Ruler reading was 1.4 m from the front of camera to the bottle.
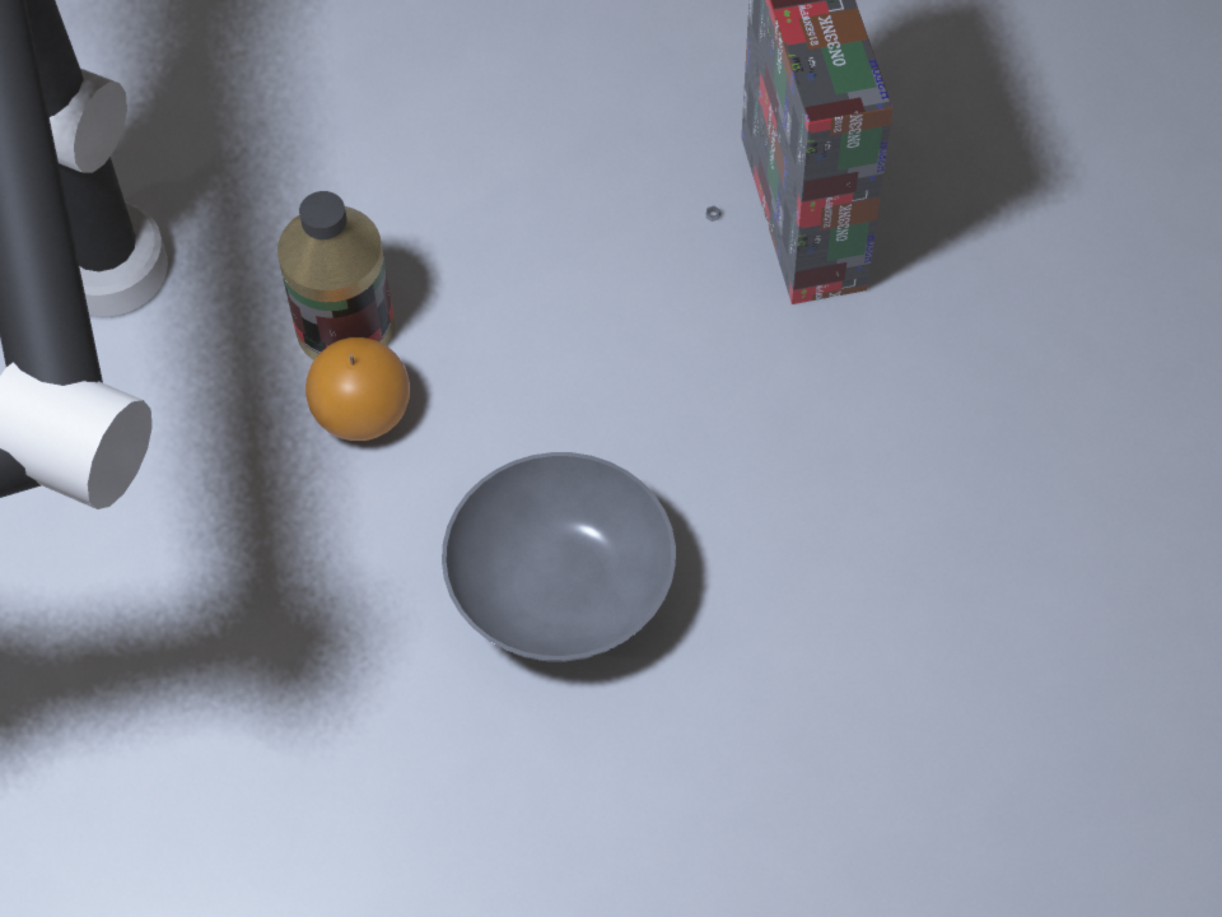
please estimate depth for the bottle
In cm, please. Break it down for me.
Distance from the camera = 140.0 cm (given)
Answer: 140.0 cm
